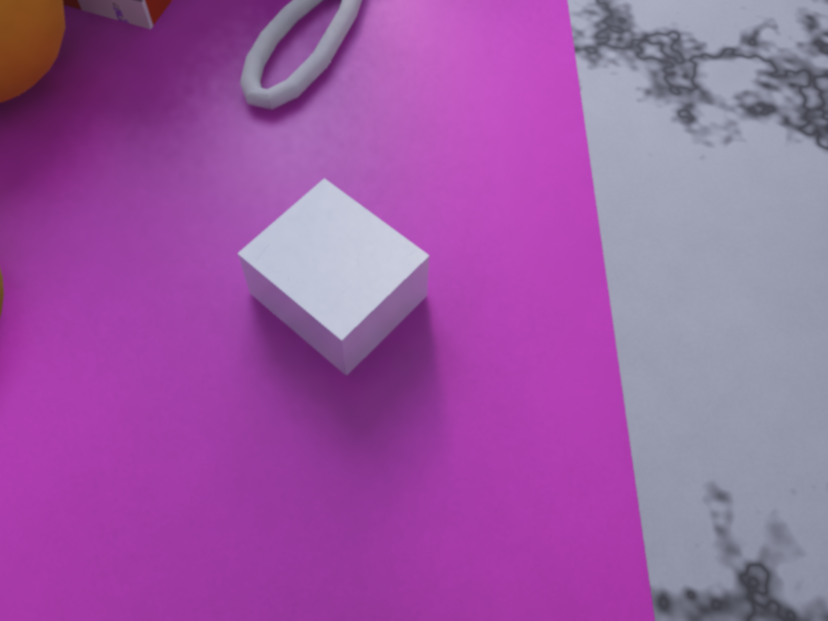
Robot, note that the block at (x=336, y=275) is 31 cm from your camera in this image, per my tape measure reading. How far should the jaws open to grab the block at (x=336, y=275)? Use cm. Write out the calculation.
Distance from the camera ≈ 31.0 cm (your figure)
Opposite edges: (276, 220), (397, 324)
Apparent span = √((397 - 276)² + (324 - 220)²) = 160 px
Focal length ≈ 870 px
True span = distance from the camera × apparent span / focal length = 31.0 × 160 / 870 = 5.7 cm
